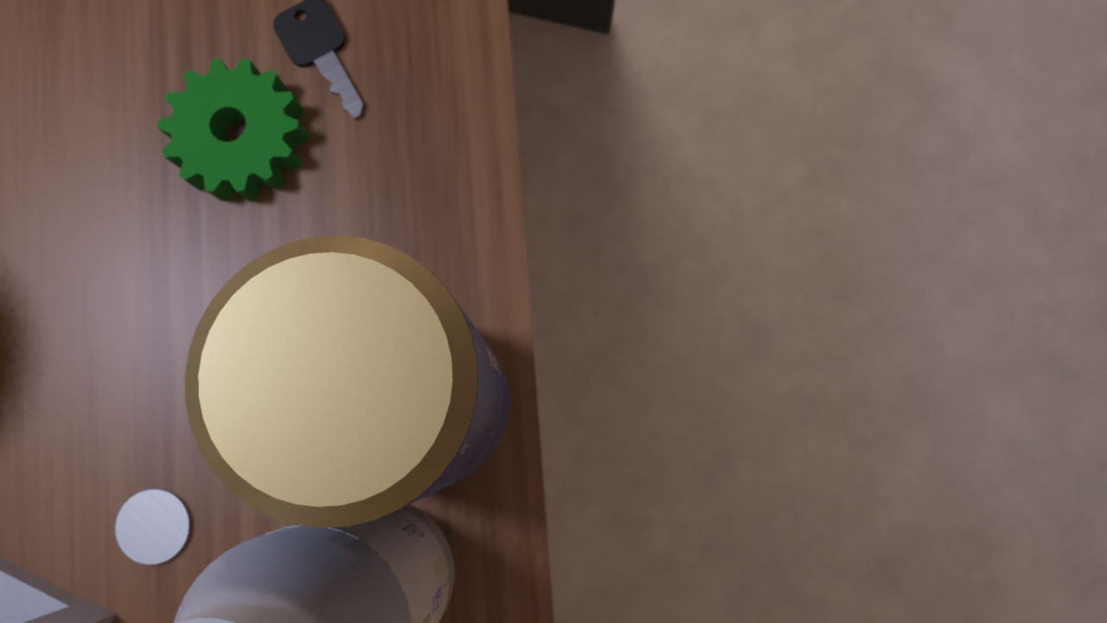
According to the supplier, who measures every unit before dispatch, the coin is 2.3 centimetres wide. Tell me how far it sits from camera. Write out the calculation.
Actual size ≈ 2.3 cm (as stated)
Edge pixels: (115, 526), (190, 526)
Apparent size = 190 - 115 = 75 px
Focal length ≈ 930 px
Distance from the camera = focal length * actual size / apparent size = 930 * 2.3 / 75 = 28.5 cm
